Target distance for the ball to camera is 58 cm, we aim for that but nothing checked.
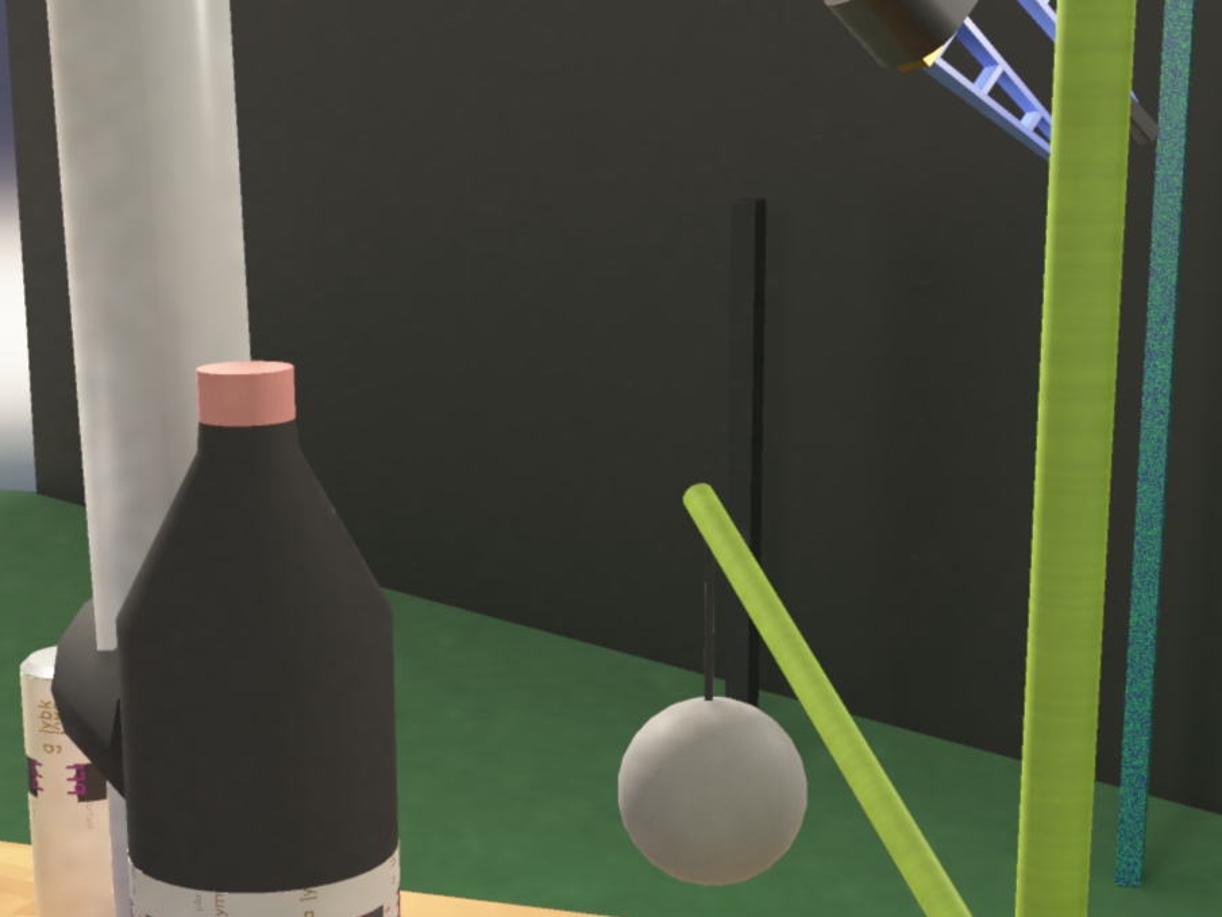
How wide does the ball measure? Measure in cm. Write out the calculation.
Distance ≈ 55.2 cm
Opposite edges: (646, 724), (778, 857)
Span in pixels = √((778 - 646)² + (857 - 724)²) = 187 px
Focal length ≈ 2190 px
Actual span = distance · span in pixels / focal length = 55.2 · 187 / 2190 = 4.7 cm
